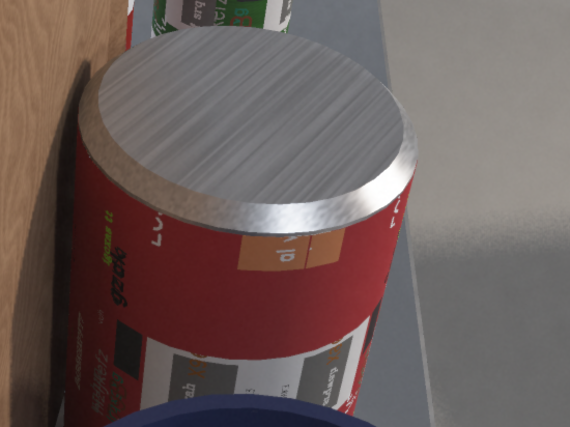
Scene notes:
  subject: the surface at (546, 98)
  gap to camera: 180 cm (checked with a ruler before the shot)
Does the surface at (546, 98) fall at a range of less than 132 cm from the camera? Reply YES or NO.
NO
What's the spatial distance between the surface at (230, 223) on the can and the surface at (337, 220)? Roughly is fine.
roughly 2 cm
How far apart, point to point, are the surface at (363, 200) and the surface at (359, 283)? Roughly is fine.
roughly 2 cm
